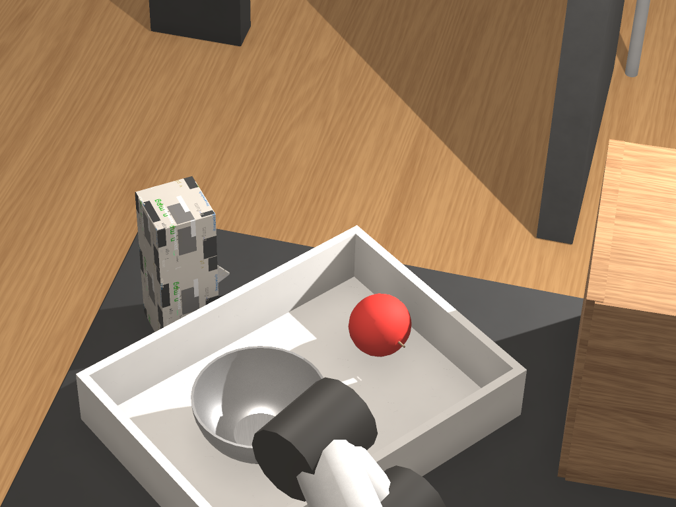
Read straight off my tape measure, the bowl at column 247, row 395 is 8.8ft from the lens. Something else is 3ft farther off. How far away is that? That comes to 11.8ft.
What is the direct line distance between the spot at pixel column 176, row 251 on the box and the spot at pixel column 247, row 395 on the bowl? I get 0.8ft.
